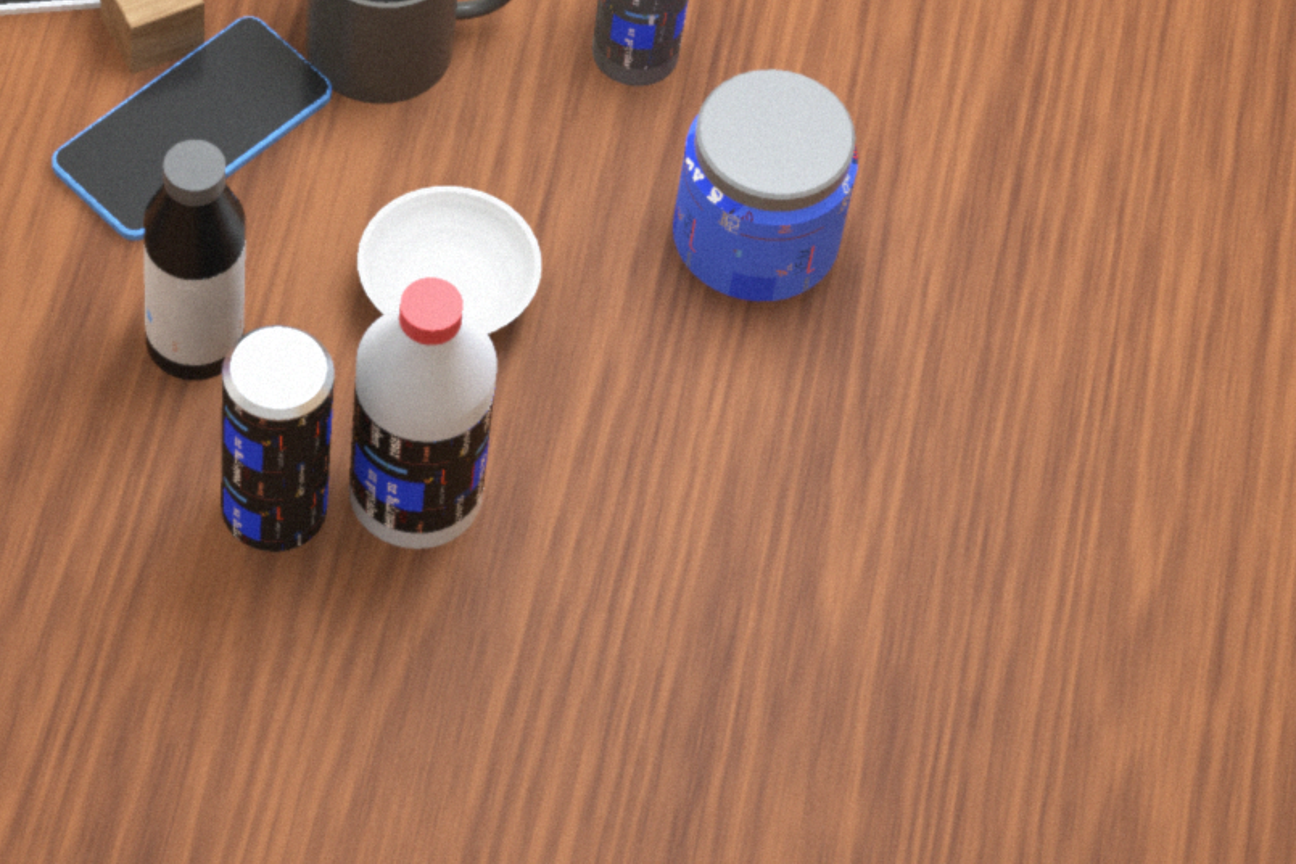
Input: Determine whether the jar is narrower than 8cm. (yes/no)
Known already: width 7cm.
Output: yes
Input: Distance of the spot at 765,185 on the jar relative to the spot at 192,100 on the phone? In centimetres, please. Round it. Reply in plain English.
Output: 26cm
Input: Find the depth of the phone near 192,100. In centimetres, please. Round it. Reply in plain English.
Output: That's 184cm.
